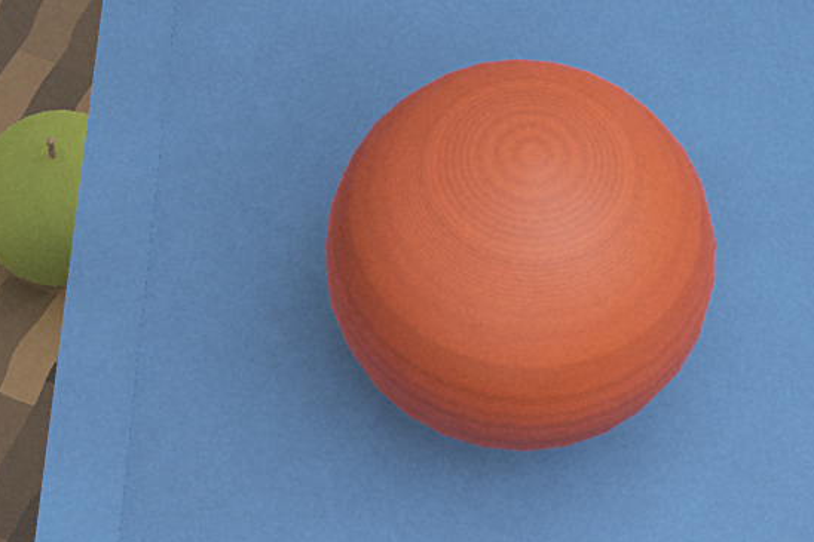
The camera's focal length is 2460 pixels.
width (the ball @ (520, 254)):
5.5 cm.
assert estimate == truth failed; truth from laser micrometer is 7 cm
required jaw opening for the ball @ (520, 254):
7 cm.
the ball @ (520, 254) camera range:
42.2 cm.
